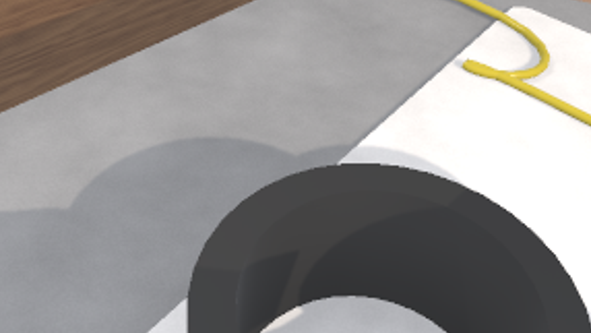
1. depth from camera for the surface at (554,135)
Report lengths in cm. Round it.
31 cm
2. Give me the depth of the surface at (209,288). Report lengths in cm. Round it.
18 cm
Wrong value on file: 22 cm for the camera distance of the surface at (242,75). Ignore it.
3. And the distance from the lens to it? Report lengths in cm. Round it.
32 cm
